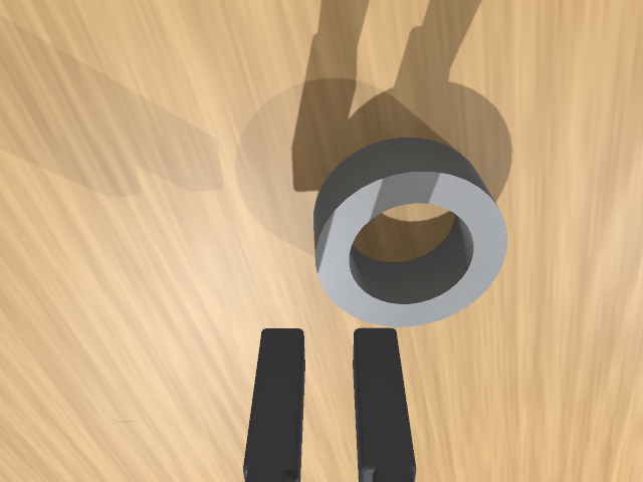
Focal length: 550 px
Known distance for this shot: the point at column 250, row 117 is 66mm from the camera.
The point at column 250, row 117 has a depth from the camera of 66mm.
